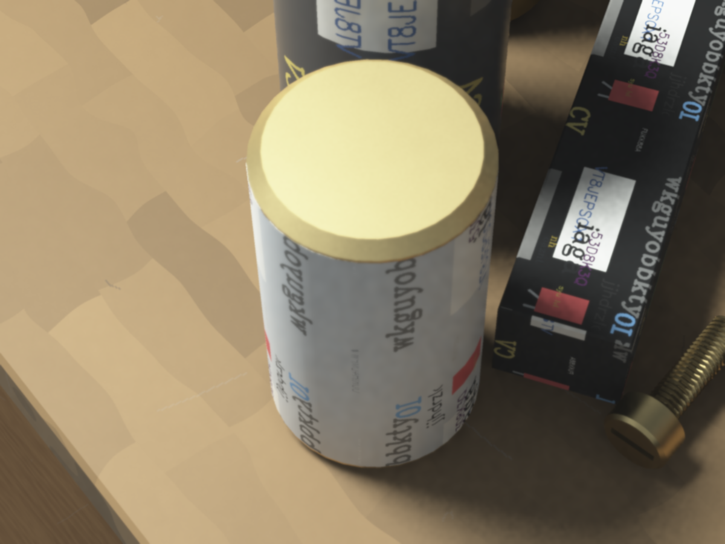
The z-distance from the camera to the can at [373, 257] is 435 millimetres.
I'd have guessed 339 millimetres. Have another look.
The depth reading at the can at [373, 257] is 435 millimetres.
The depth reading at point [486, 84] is 533 millimetres.
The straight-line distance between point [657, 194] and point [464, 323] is 99 millimetres.
